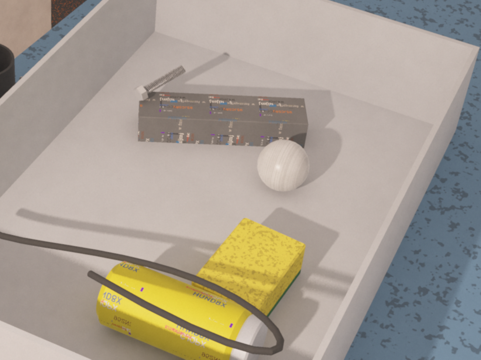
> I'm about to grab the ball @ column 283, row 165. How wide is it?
5.5 cm
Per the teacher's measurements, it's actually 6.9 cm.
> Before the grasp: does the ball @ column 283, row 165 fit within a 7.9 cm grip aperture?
yes
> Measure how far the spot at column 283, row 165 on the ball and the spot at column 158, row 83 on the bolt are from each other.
22.9 cm
